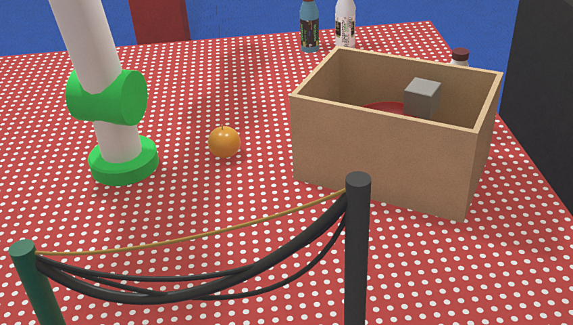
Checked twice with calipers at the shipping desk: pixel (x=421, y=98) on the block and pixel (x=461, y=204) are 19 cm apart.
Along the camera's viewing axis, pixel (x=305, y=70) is 143.6 cm out.
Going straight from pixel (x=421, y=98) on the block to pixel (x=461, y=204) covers 19 cm.
